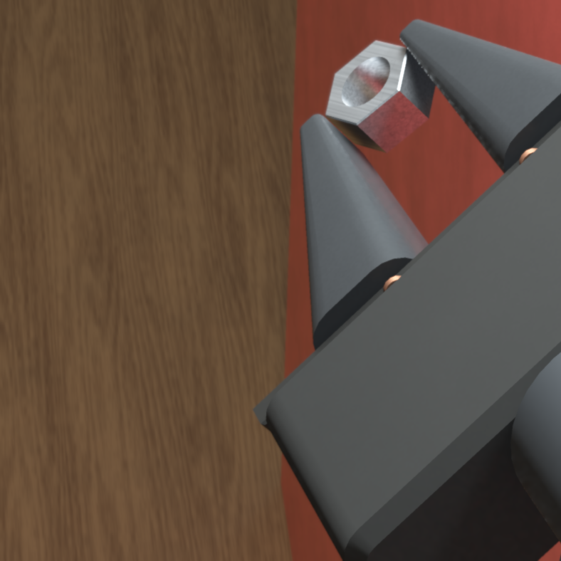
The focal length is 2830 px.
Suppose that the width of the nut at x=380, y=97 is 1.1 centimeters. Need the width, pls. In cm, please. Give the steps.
Real size = 1.1 cm (from the question)
No estimate is needed, so the answer is 1.1 cm.
